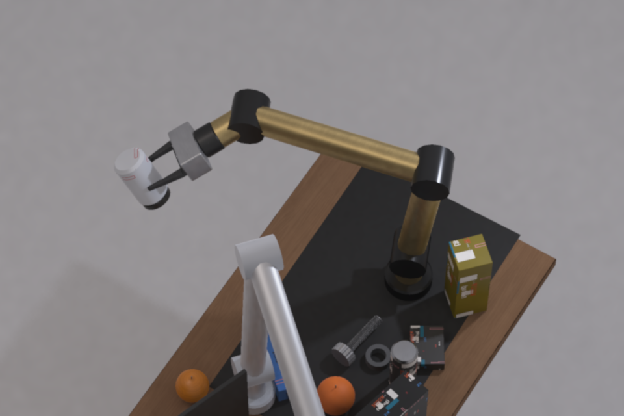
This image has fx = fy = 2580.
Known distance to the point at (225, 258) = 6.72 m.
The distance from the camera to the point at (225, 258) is 6.72 m.
